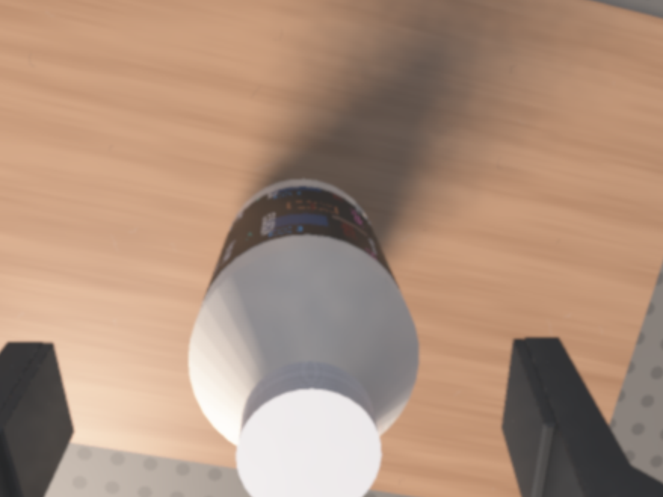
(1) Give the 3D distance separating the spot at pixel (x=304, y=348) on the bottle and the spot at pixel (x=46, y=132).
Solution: 6.6 inches
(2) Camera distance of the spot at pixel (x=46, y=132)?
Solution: 10.6 inches
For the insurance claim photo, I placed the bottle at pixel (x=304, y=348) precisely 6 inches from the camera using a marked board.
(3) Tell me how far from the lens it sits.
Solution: 6 inches
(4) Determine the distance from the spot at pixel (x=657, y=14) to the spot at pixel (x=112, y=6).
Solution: 8.1 inches
